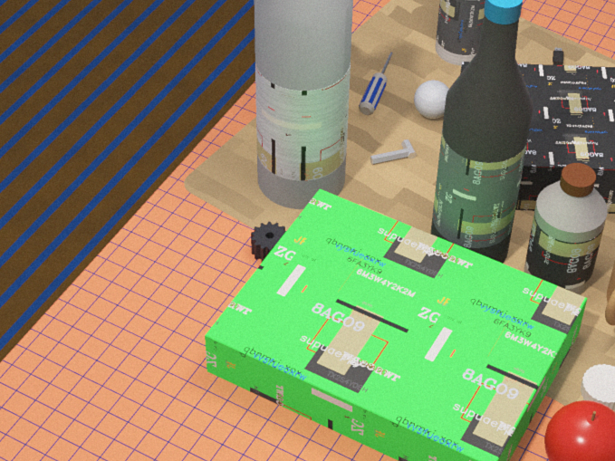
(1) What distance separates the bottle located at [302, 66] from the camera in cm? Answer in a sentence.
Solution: The camera is separated from the bottle located at [302, 66] by 124.4 cm.
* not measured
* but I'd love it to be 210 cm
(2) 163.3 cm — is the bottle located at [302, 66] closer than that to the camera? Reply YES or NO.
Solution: YES
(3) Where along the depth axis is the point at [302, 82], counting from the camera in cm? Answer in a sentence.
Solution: Seen from the camera, the point at [302, 82] lies at a depth of 125.8 cm.
